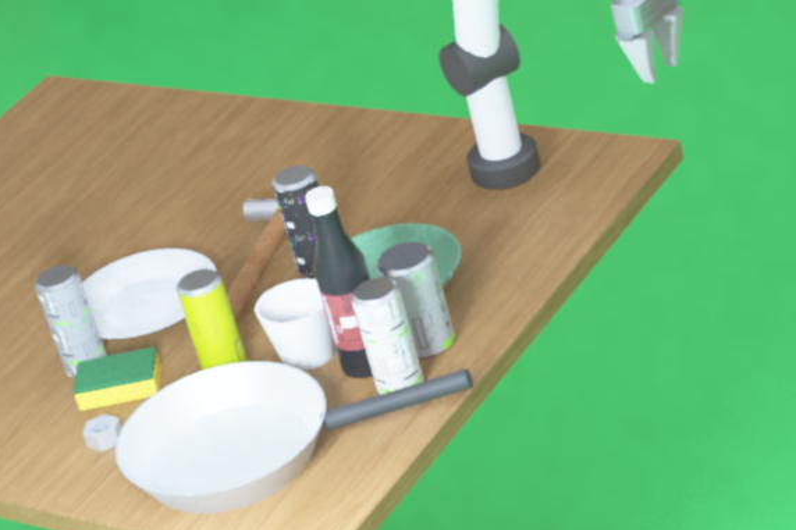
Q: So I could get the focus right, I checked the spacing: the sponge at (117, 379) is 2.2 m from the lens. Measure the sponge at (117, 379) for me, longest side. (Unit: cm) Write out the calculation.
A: Distance ~ 220.0 cm (your figure)
Edge pixels: (74, 387), (160, 370)
Apparent size = sqrt((160 - 74)**2 + (387 - 370)**2) = 88 px
Focal length ~ 2570 px
Actual size = distance * apparent size / focal length = 220.0 * 88 / 2570 = 7.5 cm
